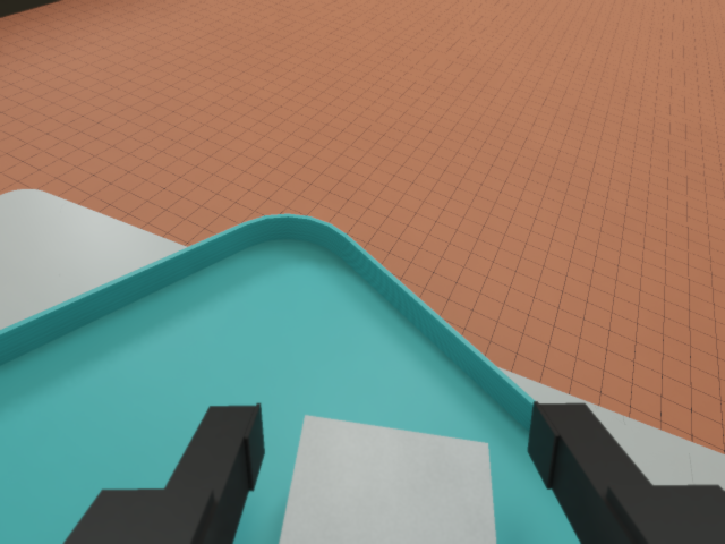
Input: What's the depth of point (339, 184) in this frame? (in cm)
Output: 27.2
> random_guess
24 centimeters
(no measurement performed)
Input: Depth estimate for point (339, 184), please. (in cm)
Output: 27.2
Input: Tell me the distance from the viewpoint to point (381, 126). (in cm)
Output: 32.2
